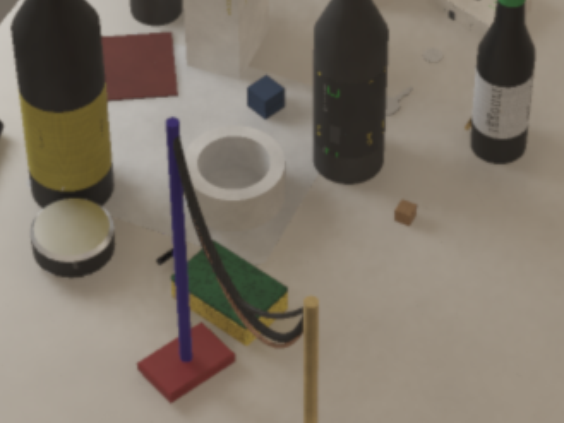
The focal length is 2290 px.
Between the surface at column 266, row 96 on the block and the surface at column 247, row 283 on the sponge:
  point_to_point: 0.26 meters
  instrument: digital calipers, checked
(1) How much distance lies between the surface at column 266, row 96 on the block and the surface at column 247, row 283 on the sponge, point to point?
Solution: I get 0.26 meters.
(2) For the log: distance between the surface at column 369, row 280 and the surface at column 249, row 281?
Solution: 0.13 meters
